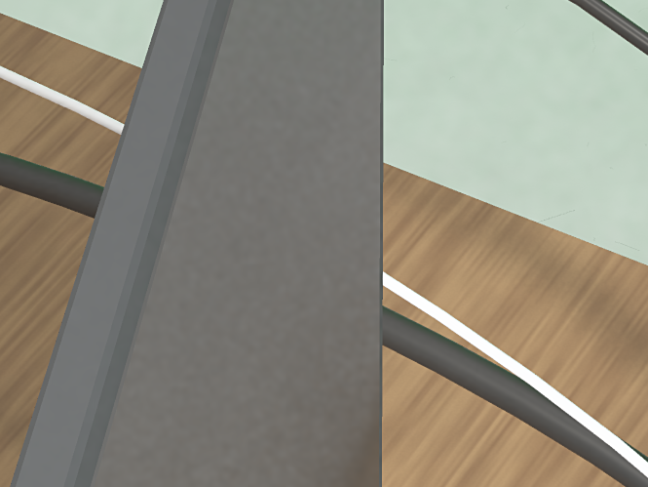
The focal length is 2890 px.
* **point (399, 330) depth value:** 82.9 centimetres
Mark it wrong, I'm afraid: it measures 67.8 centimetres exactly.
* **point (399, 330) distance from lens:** 67.8 centimetres
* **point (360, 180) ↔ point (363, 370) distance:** 5.5 centimetres
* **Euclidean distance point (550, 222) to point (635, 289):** 91.1 centimetres
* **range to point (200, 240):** 36.1 centimetres
